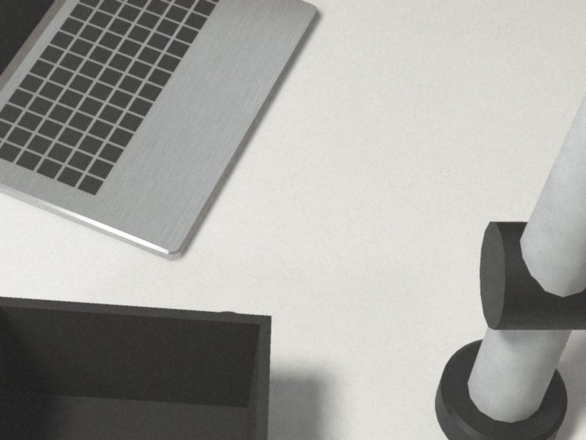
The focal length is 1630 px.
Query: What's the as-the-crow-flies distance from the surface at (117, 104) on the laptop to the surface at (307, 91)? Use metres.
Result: 0.171 meters
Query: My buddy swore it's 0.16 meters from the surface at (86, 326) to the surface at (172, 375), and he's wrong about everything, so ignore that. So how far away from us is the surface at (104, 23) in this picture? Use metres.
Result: 1.453 meters
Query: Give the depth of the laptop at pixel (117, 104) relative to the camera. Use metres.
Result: 1.398 meters
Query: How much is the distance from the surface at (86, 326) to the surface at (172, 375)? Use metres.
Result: 0.086 meters
